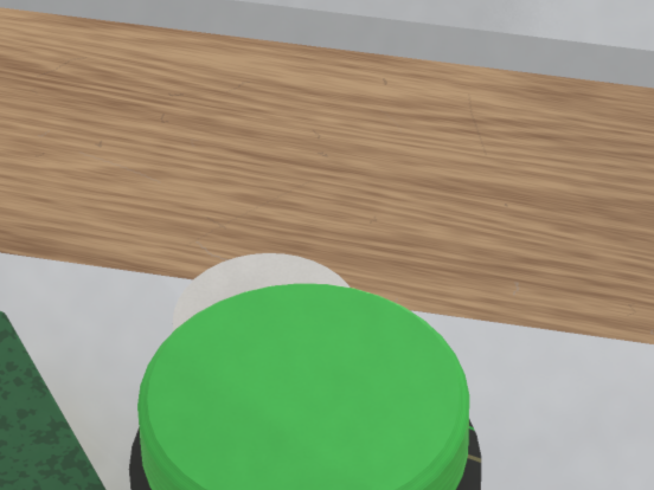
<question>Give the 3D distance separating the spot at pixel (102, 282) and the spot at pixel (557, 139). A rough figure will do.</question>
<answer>14 cm or so.</answer>
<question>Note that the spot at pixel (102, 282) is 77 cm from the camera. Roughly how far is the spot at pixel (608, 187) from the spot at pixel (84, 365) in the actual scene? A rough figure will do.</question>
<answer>I get 16 cm.</answer>
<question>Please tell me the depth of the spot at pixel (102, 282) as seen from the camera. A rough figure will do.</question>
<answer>The depth is 77 cm.</answer>
